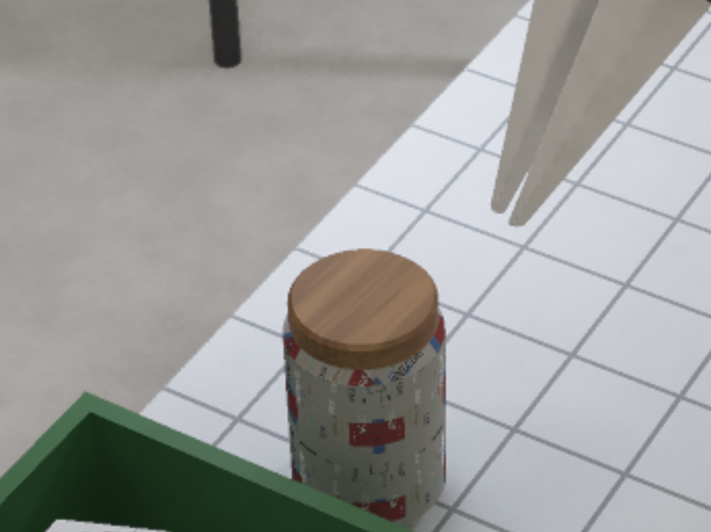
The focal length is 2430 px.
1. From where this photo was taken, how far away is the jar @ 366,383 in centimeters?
104.8 cm
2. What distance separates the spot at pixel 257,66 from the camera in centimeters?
245.5 cm
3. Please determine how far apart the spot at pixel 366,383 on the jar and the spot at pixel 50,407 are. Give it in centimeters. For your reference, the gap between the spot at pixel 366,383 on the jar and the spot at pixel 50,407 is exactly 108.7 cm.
108.7 cm
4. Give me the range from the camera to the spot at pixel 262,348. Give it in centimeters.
121.2 cm
